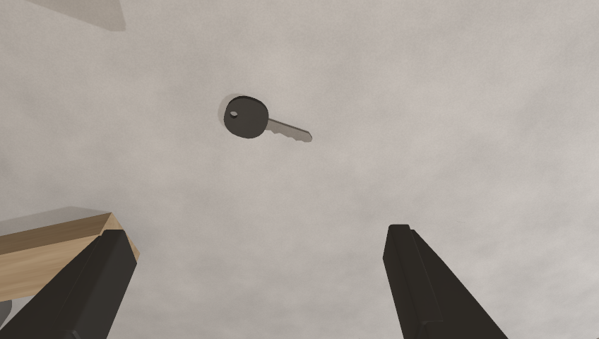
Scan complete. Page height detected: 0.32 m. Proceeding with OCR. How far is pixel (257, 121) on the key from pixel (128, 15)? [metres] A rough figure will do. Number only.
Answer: 0.07
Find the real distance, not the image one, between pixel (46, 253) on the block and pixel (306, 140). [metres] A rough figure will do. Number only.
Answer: 0.17
